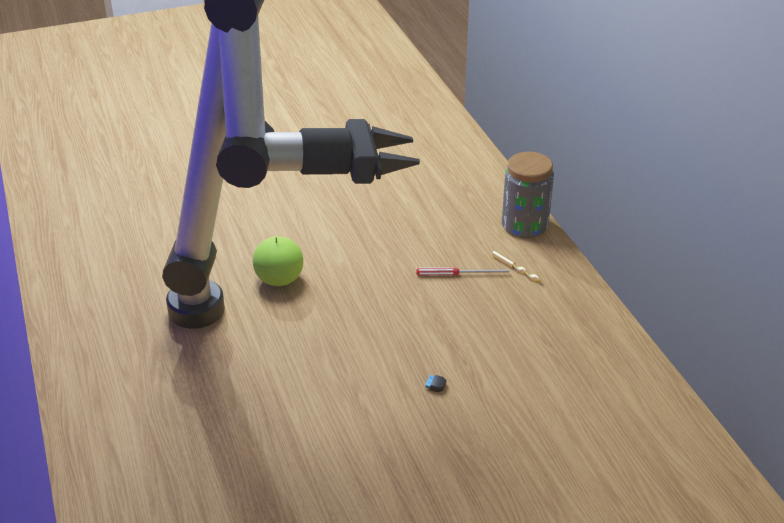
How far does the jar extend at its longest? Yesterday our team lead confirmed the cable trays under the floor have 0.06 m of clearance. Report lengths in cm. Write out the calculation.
Distance ≈ 185.1 cm
Opposite edges: (523, 237), (531, 152)
Apparent size = sqrt((531 - 523)^2 + (237 - 152)^2) = 85 px
Focal length ≈ 1120 px
Real size = distance * apparent size / focal length = 185.1 * 85 / 1120 = 14.0 cm
